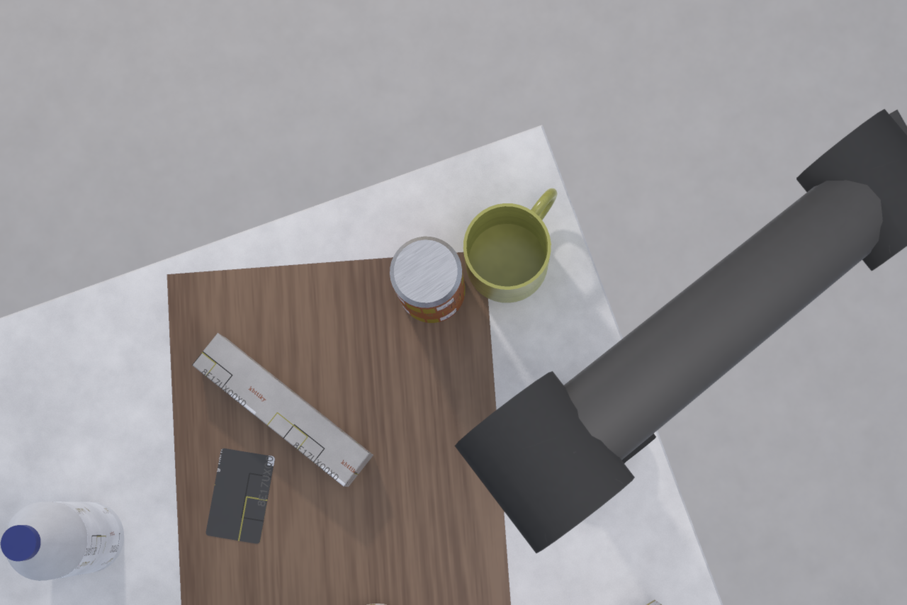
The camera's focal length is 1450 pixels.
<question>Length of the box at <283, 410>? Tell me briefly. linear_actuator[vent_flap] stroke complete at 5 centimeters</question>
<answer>around 19 centimeters</answer>
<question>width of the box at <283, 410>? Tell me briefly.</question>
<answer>Approximately 4 centimeters.</answer>
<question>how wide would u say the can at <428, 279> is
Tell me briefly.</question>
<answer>6 centimeters</answer>
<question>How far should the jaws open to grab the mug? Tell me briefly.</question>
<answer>Approximately 9 centimeters.</answer>
